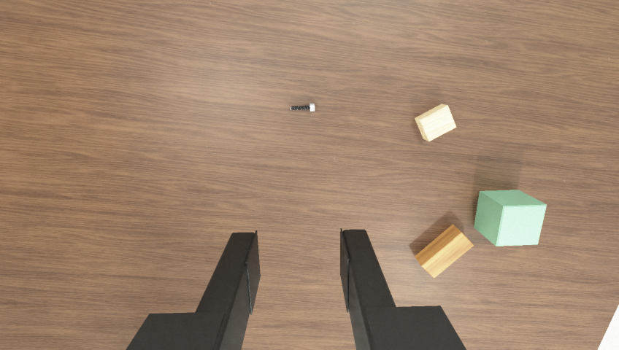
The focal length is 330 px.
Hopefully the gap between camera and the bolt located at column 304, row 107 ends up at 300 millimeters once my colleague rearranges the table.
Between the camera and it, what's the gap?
about 388 millimeters
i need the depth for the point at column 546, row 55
about 395 millimeters
